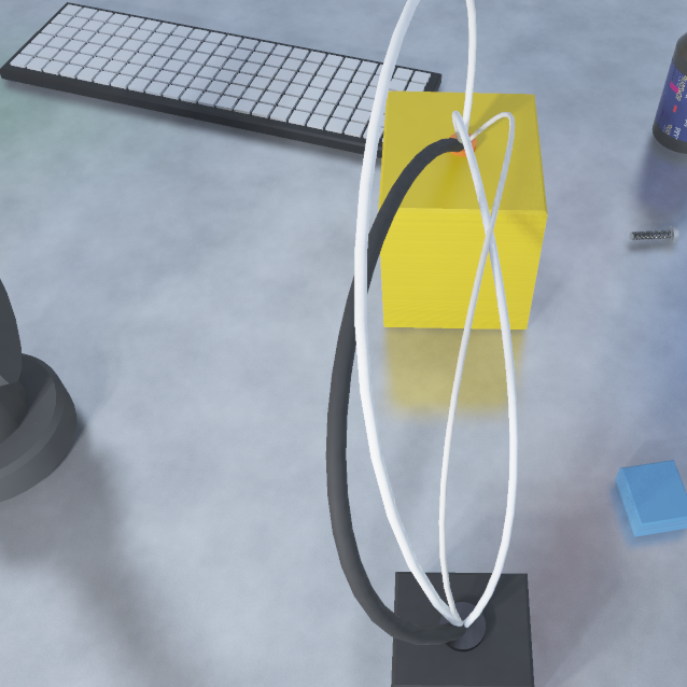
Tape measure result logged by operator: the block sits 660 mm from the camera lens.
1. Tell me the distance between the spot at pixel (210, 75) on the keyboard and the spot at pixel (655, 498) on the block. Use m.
It comes to 0.704 m.
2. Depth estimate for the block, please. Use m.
Using the given value, 0.66 m.
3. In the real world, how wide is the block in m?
0.051 m
